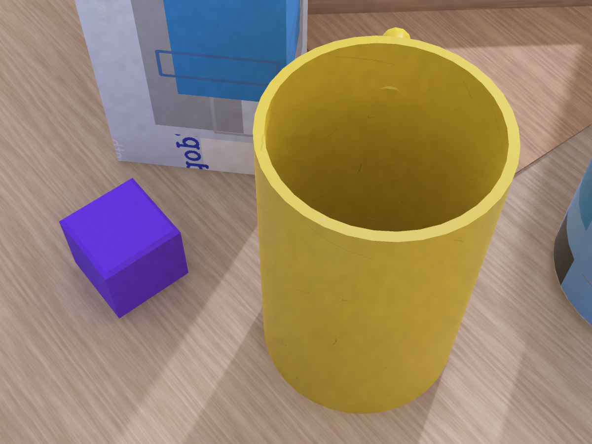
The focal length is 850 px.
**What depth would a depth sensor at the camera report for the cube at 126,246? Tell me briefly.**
Approximately 29.8 cm.

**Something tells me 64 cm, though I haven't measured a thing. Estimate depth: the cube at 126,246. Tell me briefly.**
It's about 29.8 cm away.

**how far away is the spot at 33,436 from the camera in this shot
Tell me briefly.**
That's 29.2 cm.

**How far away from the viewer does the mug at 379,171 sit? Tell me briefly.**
It's roughly 29.2 cm from the lens.

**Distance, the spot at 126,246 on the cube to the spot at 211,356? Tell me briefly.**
roughly 5 cm

